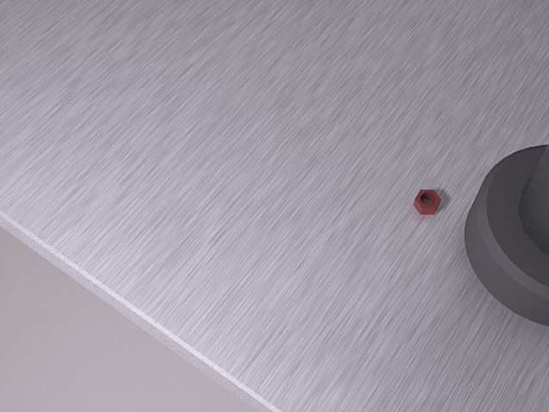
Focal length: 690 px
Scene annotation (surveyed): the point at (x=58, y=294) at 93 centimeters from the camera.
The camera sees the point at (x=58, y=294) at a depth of 93 centimeters.
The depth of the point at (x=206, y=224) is 31.4 centimeters.
